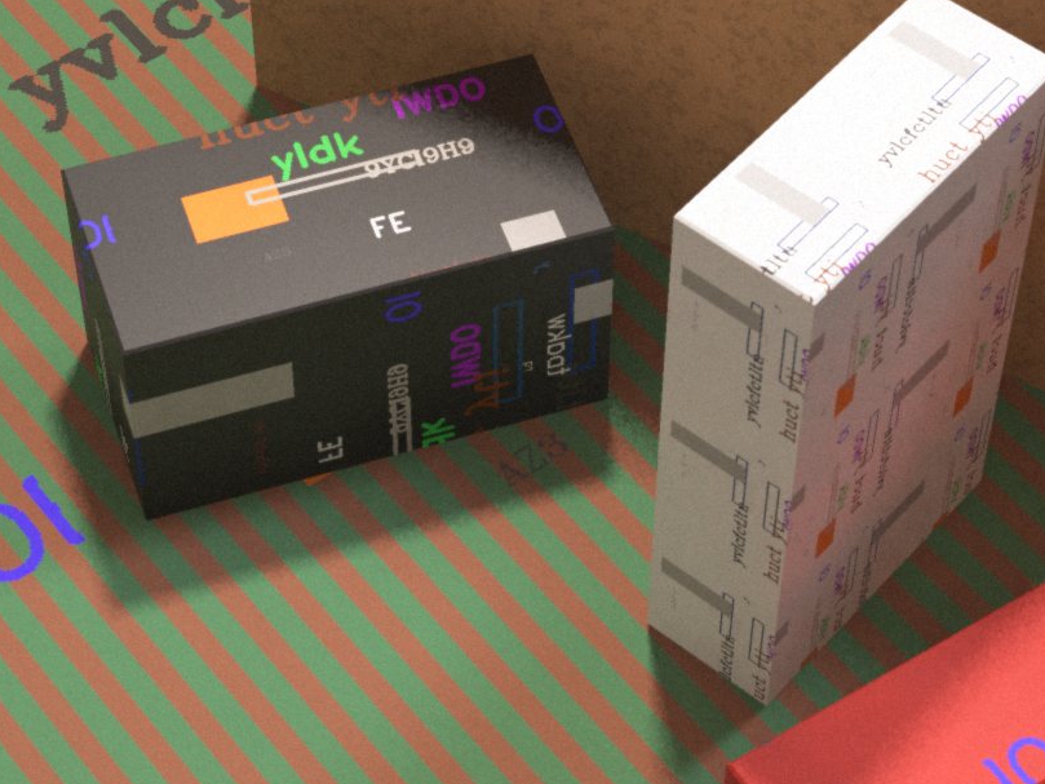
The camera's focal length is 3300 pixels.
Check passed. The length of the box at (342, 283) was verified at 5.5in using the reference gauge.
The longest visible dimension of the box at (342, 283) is 5.5in.
